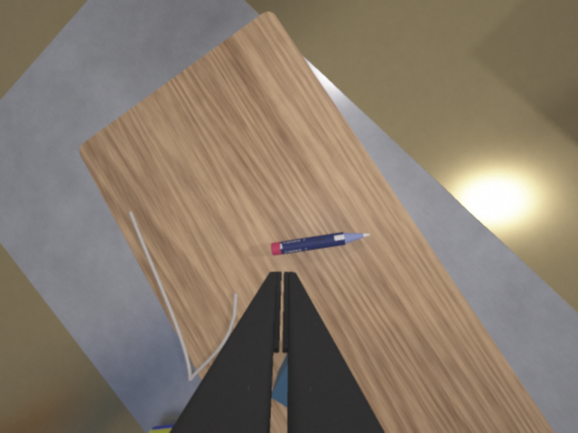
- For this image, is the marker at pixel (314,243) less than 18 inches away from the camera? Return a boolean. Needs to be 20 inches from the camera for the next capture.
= True
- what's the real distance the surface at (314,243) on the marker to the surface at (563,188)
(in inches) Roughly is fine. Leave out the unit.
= 58
